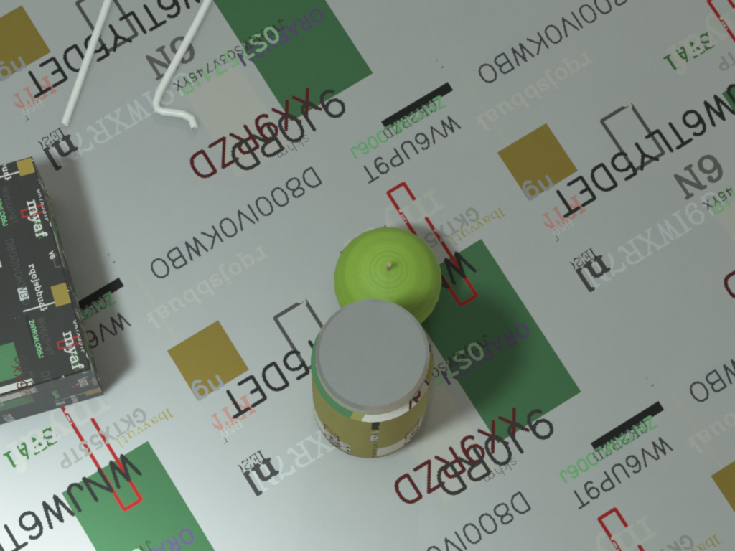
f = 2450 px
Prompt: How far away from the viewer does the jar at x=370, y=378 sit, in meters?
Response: 1.2 m

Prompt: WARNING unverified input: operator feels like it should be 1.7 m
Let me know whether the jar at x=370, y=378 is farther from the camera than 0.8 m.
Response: yes

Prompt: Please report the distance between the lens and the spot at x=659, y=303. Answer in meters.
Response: 1.4 m

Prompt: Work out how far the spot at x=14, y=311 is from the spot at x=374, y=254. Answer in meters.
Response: 0.2 m

